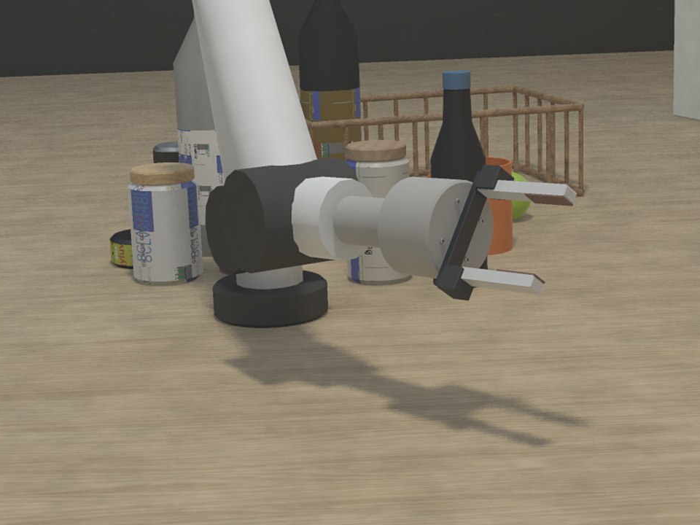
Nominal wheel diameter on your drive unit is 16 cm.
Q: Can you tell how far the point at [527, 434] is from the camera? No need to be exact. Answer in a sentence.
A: The distance from the camera to the point at [527, 434] is 116 cm.
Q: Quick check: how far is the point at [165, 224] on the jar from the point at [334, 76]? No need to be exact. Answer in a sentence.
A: Taking depth into account, the point at [165, 224] on the jar and the point at [334, 76] are 56 cm apart.
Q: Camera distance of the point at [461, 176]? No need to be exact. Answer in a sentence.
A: The camera is separated from the point at [461, 176] by 159 cm.
